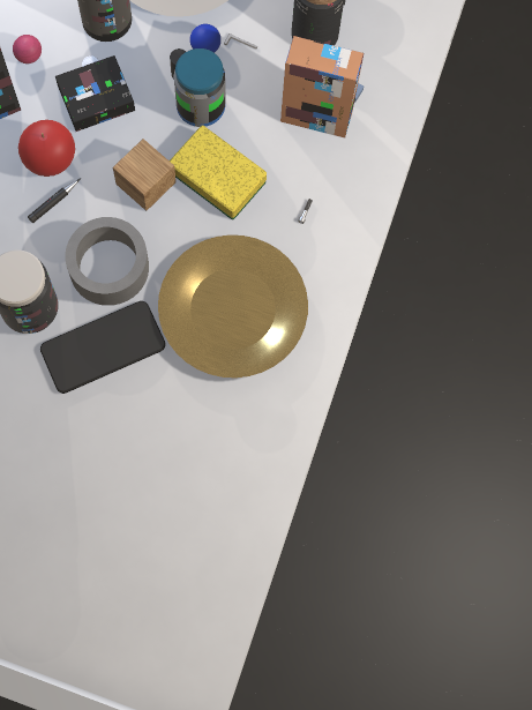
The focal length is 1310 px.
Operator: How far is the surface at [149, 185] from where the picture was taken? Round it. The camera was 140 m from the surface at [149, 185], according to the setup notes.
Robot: 140 m can't be right. It looks like about 1.7 m.
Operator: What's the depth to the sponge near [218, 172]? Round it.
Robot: roughly 1.7 m
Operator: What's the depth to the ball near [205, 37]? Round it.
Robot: roughly 1.7 m
